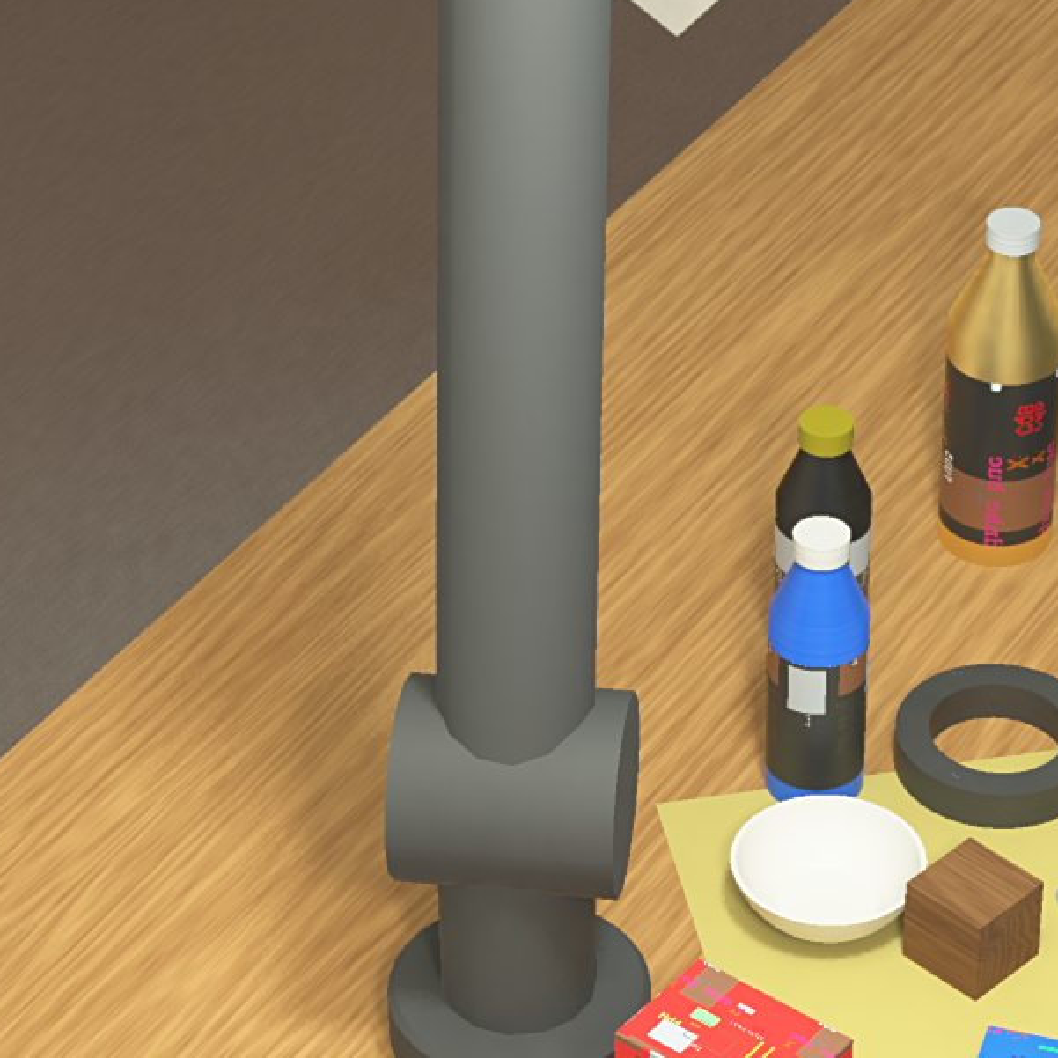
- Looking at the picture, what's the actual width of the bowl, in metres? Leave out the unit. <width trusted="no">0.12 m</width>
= 0.1
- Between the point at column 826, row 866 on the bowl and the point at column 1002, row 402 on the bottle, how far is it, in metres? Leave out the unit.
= 0.31
